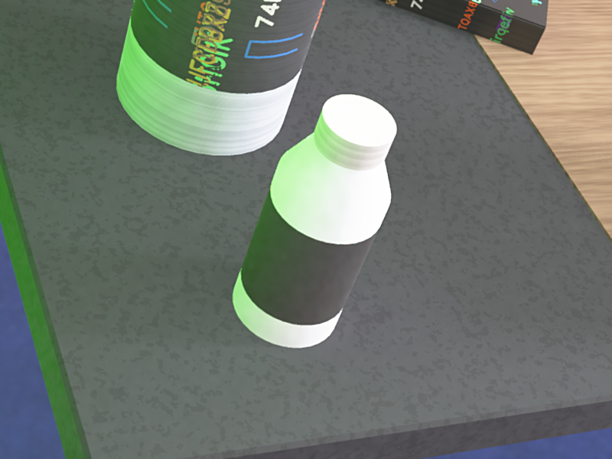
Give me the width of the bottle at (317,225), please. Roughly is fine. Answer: About 5 centimeters
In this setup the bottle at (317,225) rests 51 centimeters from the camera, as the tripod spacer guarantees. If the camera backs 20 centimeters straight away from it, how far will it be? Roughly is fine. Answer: 71 centimeters
